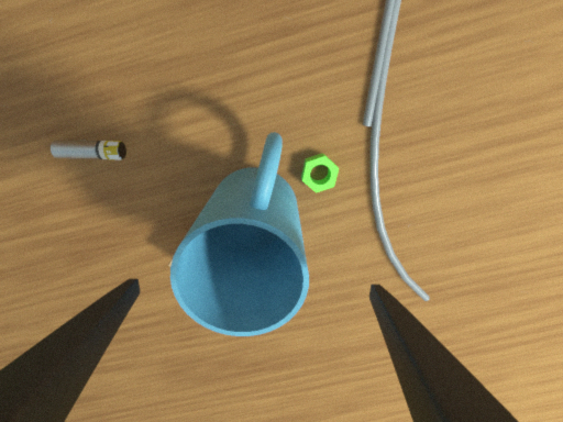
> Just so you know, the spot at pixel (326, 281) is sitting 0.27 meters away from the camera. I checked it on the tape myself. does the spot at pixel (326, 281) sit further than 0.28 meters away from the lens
No
